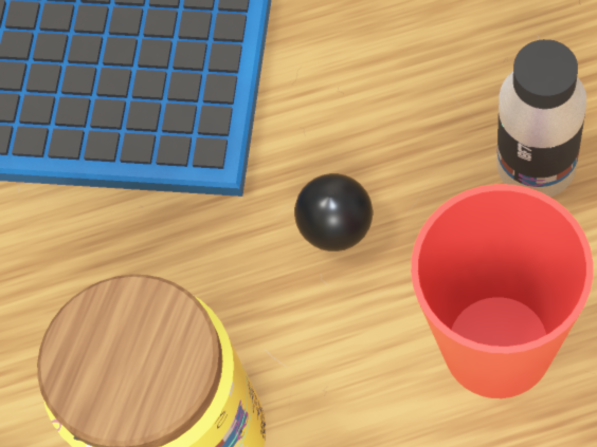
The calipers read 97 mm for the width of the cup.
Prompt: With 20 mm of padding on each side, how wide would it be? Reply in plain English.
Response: That would be 137 mm.

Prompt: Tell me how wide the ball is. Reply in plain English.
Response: 48 mm wide.

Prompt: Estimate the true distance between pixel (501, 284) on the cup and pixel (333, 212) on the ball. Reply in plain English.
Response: It comes to 112 mm.

